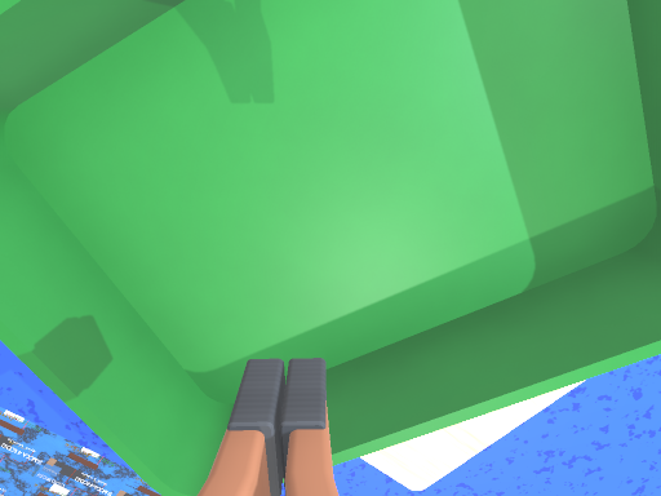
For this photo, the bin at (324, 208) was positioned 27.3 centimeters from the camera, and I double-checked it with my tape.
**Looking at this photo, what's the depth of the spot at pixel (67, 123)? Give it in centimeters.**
The scene depth at the spot at pixel (67, 123) is 24.9 cm.

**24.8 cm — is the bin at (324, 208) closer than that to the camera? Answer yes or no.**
no

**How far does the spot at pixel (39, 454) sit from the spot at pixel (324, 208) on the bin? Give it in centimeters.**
Measured in 3D, the distance from the spot at pixel (324, 208) on the bin to the spot at pixel (39, 454) is 228.3 cm.

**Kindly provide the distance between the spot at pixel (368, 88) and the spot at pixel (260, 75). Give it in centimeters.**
The 3D distance between the spot at pixel (368, 88) and the spot at pixel (260, 75) comes to 7.2 cm.

